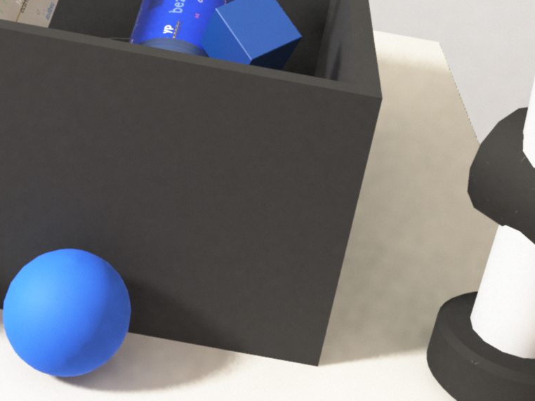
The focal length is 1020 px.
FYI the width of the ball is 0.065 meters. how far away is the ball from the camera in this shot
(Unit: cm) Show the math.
Actual size ≈ 6.5 cm (your figure)
Edges: (3, 312), (130, 312)
Apparent size = 130 - 3 = 127 px
Distance from the camera = focal length * actual size / apparent size = 1020 * 6.5 / 127 = 52.2 cm
